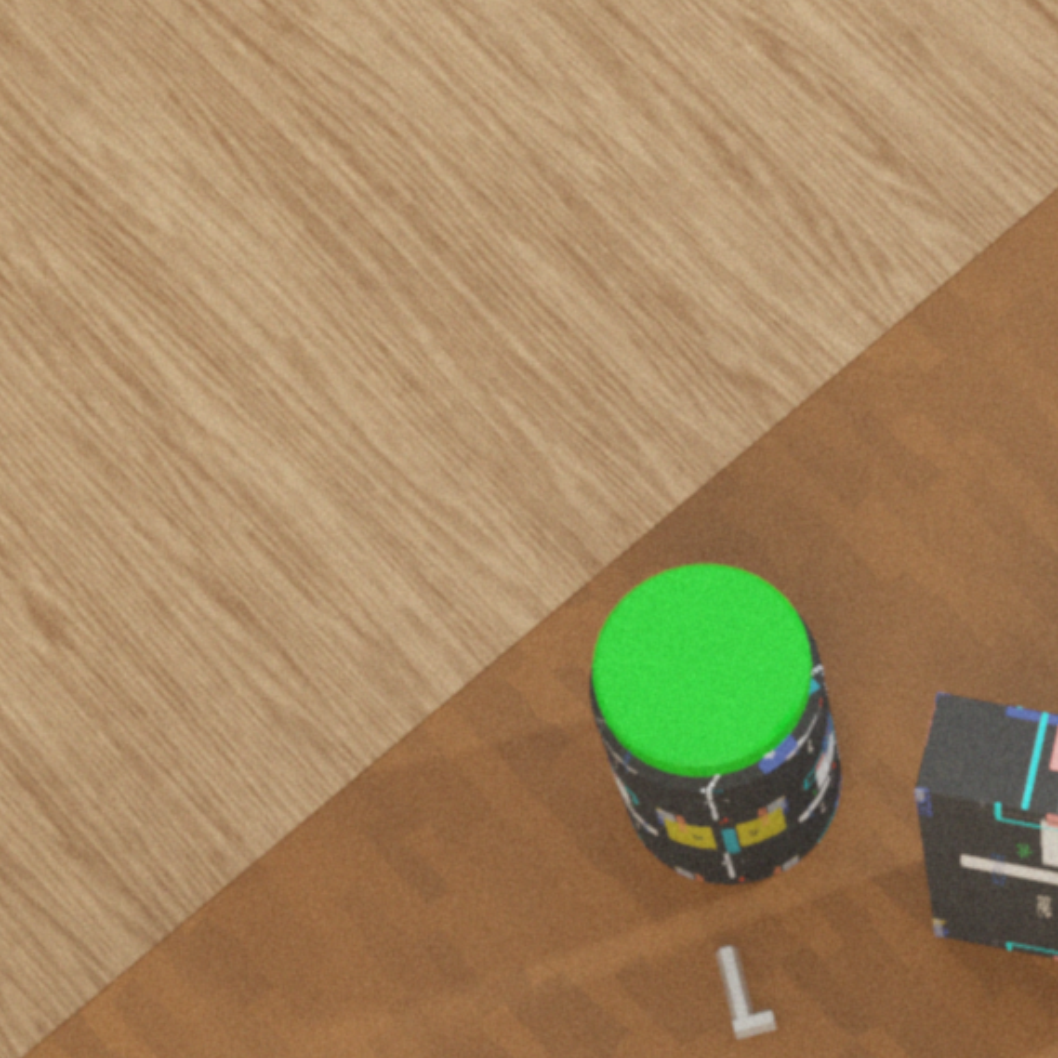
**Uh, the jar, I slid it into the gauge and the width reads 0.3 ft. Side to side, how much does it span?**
0.3 ft

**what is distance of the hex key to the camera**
about 5.4 ft

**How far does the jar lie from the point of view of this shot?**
about 5 ft

